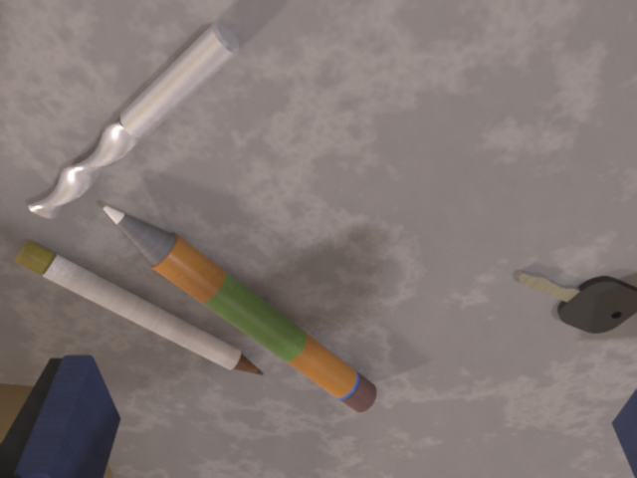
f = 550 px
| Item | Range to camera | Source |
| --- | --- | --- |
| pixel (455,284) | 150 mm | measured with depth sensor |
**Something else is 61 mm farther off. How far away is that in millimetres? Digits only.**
211

